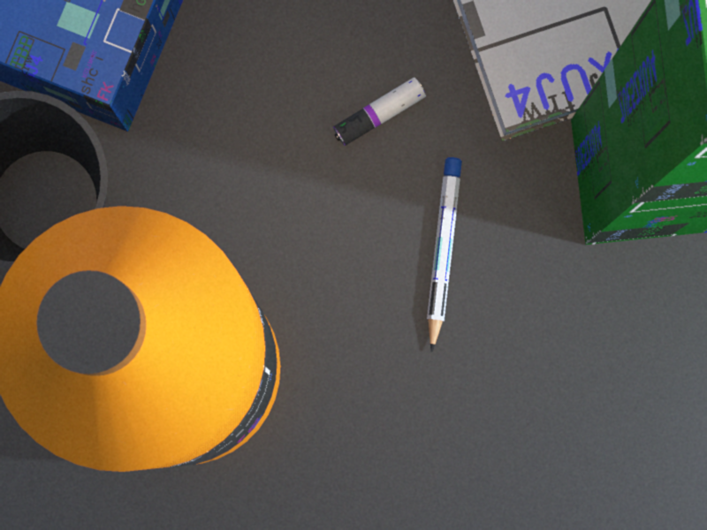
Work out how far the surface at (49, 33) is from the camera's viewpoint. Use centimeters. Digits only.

80

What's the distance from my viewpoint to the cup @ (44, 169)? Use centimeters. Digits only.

85

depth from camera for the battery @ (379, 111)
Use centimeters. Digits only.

85

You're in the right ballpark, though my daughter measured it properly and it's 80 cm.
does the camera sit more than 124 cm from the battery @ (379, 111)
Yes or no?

no

